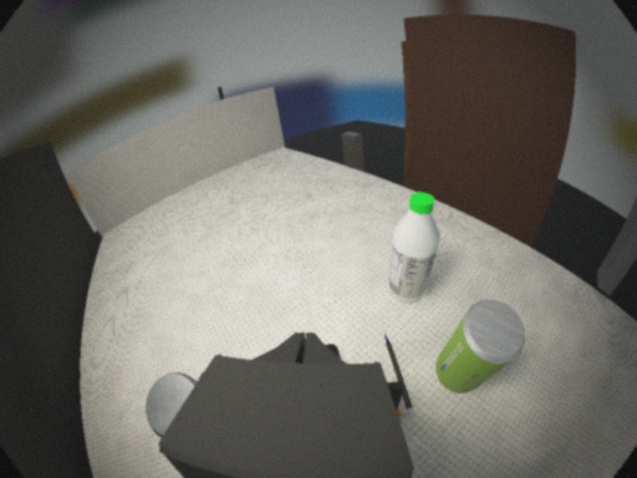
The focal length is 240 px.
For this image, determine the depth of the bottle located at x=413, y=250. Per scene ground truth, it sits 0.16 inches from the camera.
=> Roughly 10.6 inches. The 0.16 inches figure must have the wrong number or unit.
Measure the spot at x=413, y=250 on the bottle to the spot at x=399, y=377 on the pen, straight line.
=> 6.2 inches
